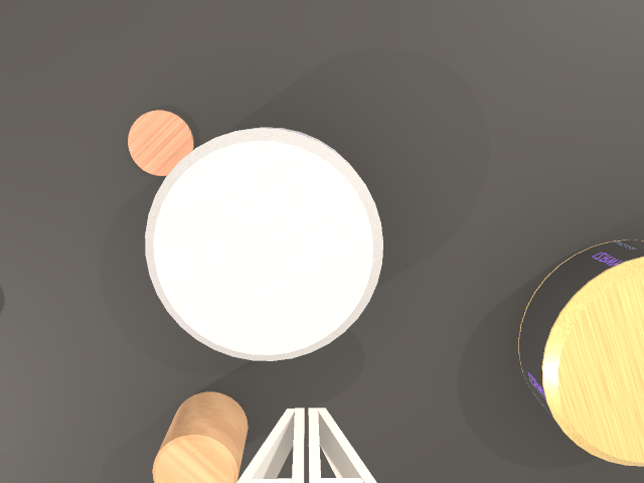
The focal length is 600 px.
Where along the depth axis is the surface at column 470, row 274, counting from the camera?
24.8 cm

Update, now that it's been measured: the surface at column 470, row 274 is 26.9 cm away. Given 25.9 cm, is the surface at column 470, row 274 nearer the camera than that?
No

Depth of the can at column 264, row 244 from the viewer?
22.6 cm

